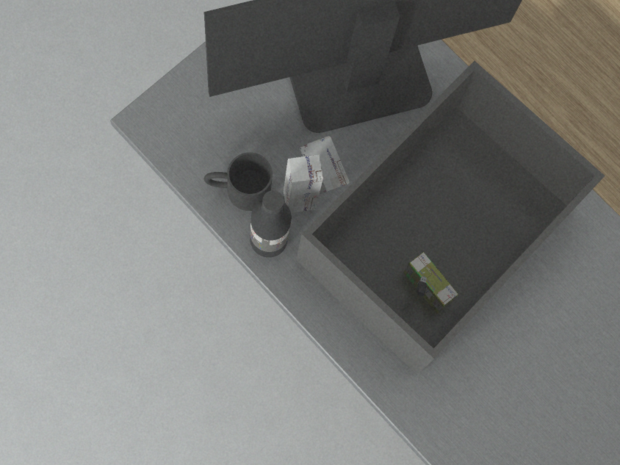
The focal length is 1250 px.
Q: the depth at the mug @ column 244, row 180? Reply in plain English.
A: About 2 m.
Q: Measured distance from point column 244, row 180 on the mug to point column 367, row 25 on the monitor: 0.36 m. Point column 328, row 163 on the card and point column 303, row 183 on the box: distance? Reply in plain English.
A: 0.19 m
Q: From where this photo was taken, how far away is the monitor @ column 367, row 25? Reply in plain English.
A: Depth: 1.79 m.
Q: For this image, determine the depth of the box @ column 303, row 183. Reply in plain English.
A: Depth: 1.84 m.
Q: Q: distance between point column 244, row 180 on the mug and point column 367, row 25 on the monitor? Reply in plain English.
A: 0.36 m
